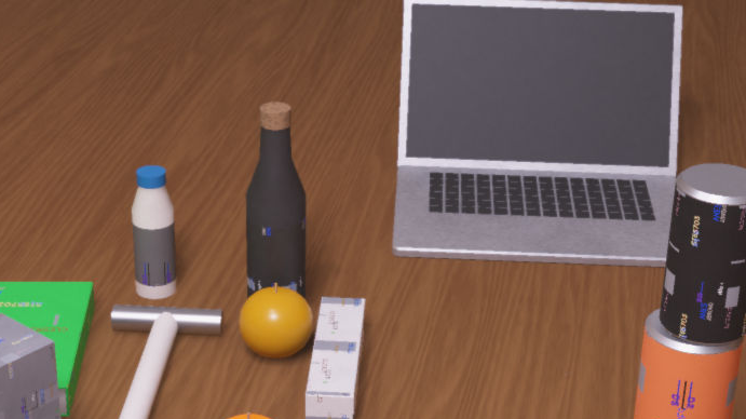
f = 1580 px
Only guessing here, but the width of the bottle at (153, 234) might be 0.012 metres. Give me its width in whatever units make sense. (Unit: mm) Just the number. 42
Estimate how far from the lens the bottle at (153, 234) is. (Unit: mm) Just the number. 1631
